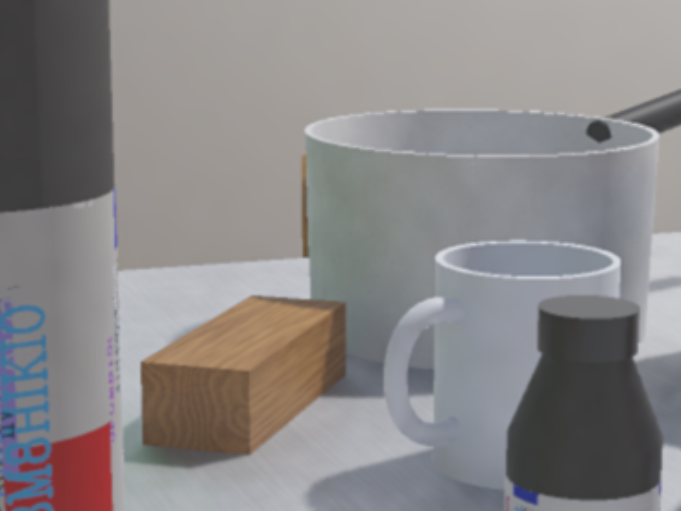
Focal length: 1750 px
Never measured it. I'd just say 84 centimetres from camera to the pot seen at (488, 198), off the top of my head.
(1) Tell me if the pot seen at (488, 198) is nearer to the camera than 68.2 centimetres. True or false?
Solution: False.
